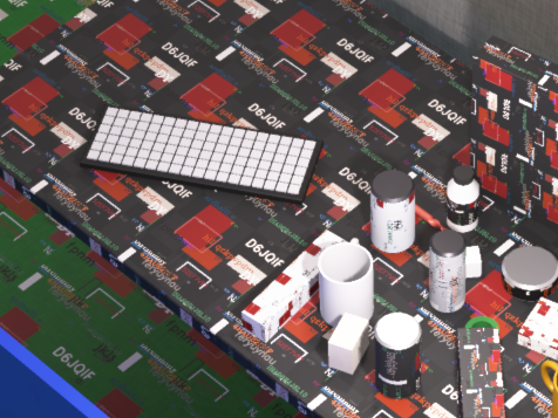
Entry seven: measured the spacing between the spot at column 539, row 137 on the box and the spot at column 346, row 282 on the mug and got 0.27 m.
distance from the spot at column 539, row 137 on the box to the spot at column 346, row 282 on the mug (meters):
0.27
